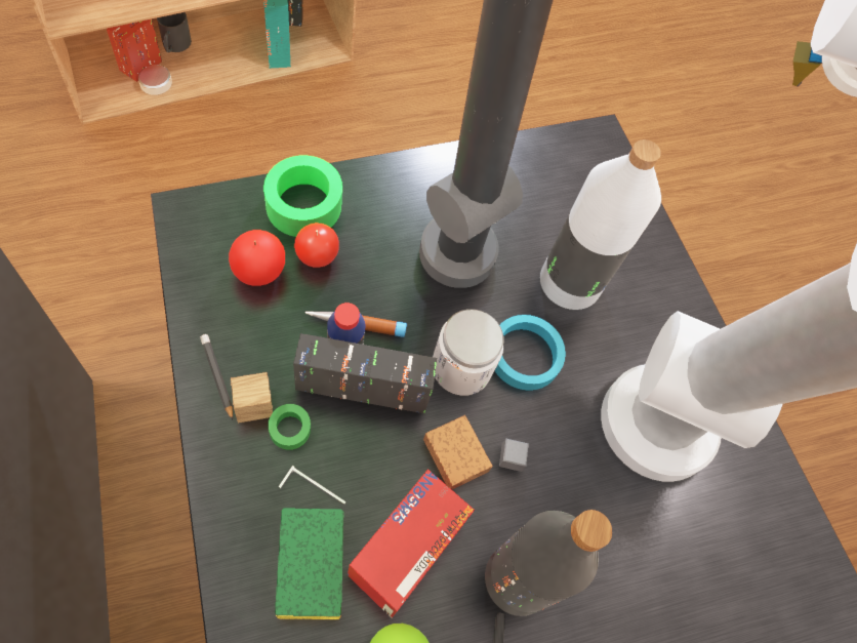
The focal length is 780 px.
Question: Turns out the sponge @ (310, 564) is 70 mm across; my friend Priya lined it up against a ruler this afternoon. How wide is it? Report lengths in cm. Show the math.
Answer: Real size = 7.0 cm (as stated)
No estimate is needed, so the answer is 7.0 cm.
